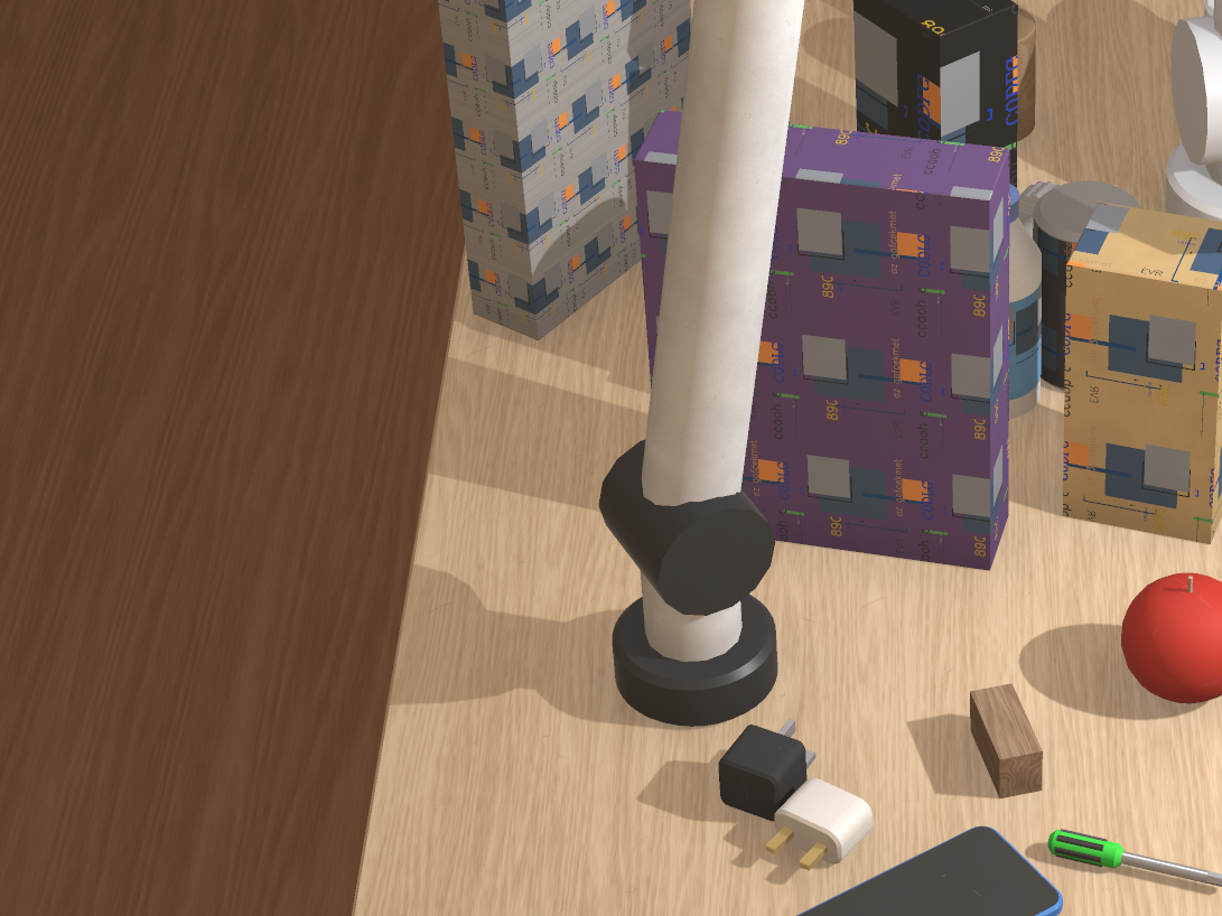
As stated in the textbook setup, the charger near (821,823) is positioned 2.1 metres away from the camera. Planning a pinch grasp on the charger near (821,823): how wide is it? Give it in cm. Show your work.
Depth = 210.0 cm (as stated)
Edges: (779, 808), (855, 844)
Size in the image = √((855 − 779)² + (844 − 808)²) = 84 px
Focal length ≈ 3490 px
Physical size = depth × size in the image / focal length = 210.0 × 84 / 3490 = 5.1 cm
